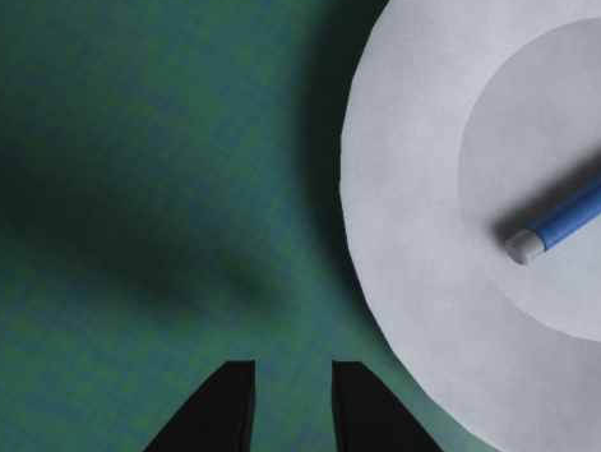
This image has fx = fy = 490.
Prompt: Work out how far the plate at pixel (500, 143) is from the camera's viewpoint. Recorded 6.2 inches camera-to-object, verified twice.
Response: 6.2 inches.

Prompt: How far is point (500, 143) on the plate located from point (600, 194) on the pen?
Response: About 1.3 inches.

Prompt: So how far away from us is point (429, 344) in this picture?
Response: About 5.6 inches.

